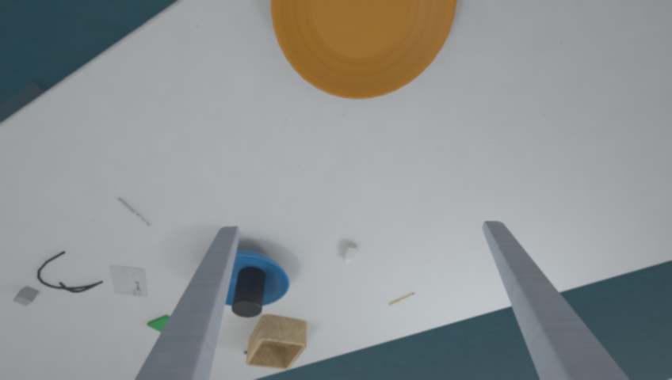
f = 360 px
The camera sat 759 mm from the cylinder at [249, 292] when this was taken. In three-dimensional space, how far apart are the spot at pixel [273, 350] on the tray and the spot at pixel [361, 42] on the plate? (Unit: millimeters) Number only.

917

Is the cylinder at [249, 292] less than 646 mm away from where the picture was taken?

no

